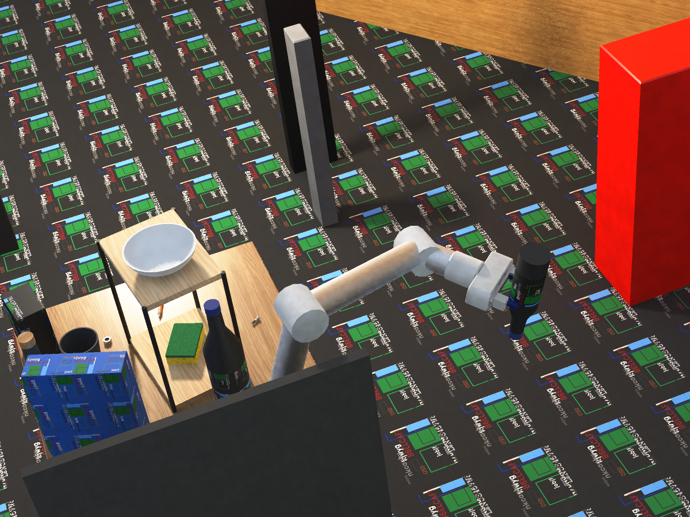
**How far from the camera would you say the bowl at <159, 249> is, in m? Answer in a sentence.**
The z-distance from the camera to the bowl at <159, 249> is 2.53m.

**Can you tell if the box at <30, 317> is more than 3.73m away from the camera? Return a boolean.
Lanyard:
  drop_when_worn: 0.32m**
false

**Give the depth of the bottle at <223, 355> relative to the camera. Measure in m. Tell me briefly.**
The camera depth at the bottle at <223, 355> is 2.43m.

